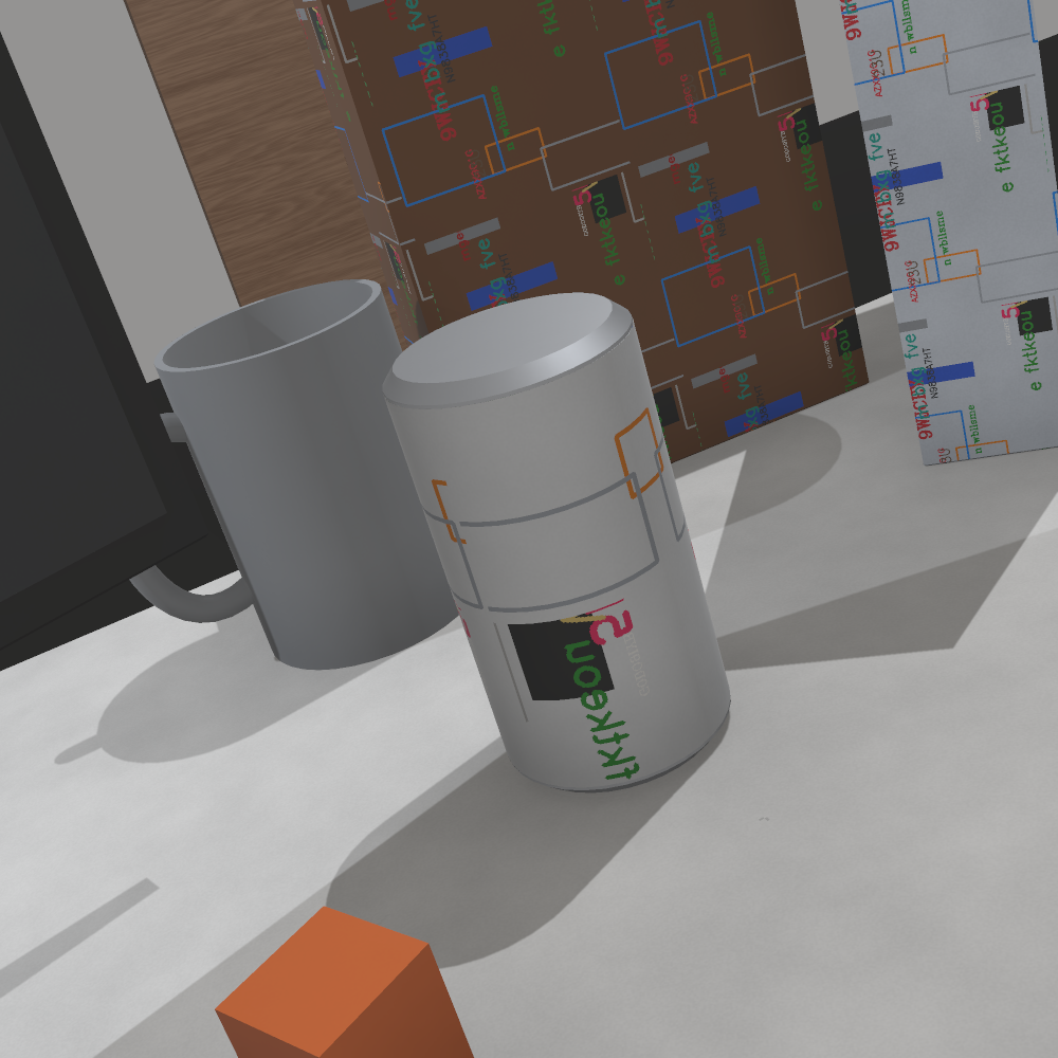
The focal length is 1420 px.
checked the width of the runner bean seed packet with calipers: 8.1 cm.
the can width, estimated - 6.4 cm
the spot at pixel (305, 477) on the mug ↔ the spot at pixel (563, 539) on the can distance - 14.1 cm
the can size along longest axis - 13.2 cm
